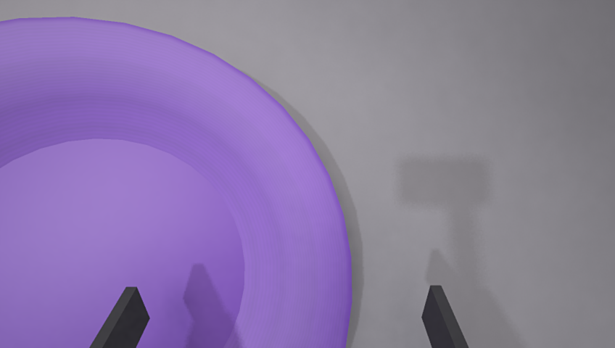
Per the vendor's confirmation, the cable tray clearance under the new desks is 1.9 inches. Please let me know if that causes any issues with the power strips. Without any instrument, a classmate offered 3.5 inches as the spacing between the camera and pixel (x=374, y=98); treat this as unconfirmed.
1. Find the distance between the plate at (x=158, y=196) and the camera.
The depth of the plate at (x=158, y=196) is 6.1 inches.
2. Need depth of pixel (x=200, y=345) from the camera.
The scene depth at pixel (x=200, y=345) is 5.9 inches.
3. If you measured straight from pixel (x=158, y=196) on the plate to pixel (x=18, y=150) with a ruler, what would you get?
The distance from pixel (x=158, y=196) on the plate to pixel (x=18, y=150) is 2.5 inches.
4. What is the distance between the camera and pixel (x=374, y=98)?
The camera is separated from pixel (x=374, y=98) by 7.5 inches.
